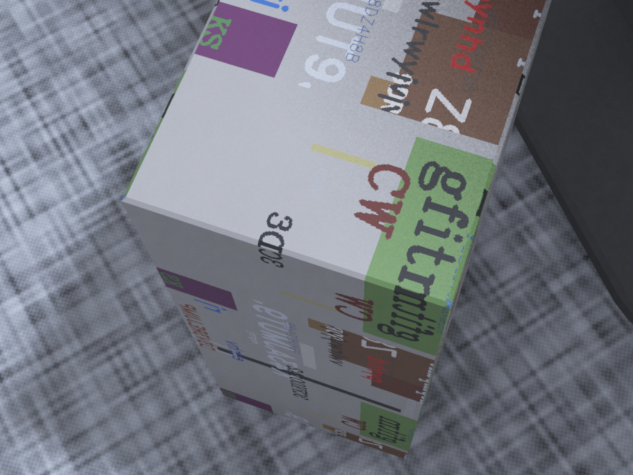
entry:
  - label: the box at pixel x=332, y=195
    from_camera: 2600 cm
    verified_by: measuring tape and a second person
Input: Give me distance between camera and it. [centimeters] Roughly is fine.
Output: About 18 cm, going by the photo. Is 2600 cm a typo?
